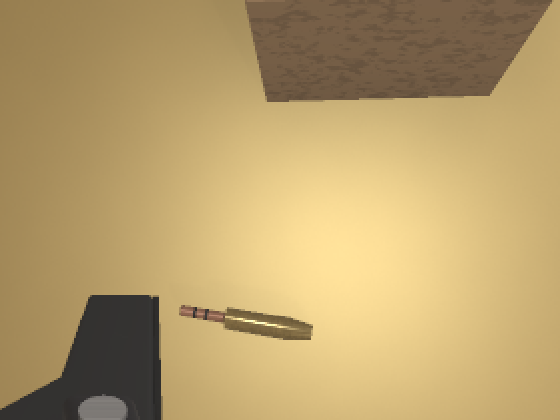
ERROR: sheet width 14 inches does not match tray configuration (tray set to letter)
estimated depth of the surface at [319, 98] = 12 inches.
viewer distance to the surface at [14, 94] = 12 inches.
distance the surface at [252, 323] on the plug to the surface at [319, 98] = 3 inches.
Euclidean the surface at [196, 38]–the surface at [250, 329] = 4 inches.
